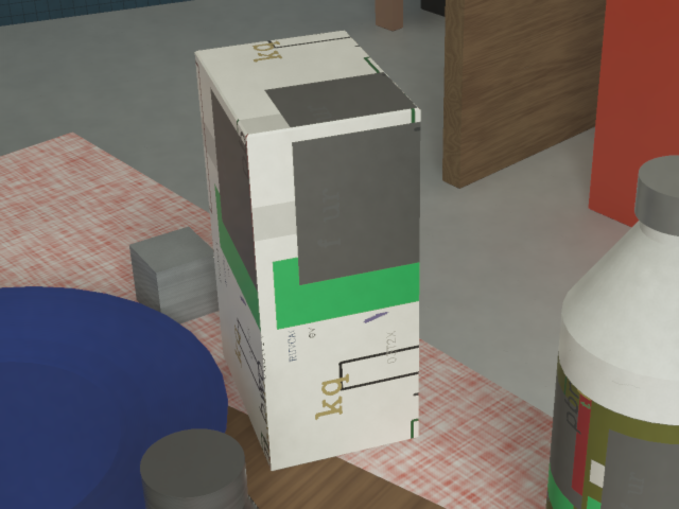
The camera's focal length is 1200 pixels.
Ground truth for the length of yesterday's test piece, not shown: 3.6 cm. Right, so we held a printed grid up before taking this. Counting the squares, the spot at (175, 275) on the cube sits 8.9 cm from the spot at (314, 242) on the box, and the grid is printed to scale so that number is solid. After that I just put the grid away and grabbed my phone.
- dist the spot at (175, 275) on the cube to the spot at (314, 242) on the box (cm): 8.9
